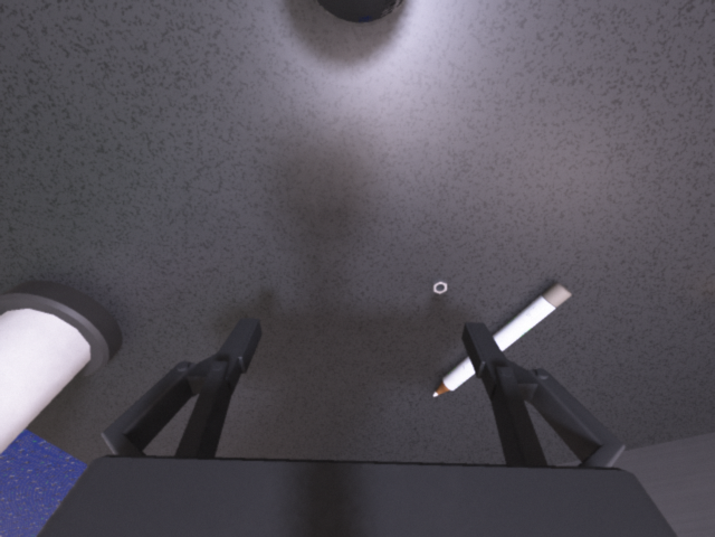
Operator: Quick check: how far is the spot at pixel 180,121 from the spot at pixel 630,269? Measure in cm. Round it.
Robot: About 32 centimetres.
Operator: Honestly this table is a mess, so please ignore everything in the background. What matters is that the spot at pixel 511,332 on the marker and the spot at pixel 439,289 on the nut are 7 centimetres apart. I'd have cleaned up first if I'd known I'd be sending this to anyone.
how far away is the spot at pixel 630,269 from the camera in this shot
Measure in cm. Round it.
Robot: 23 centimetres.
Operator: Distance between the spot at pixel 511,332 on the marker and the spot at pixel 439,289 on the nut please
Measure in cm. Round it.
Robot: I get 7 centimetres.
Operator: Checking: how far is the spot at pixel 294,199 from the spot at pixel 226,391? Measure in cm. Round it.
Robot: It comes to 12 centimetres.
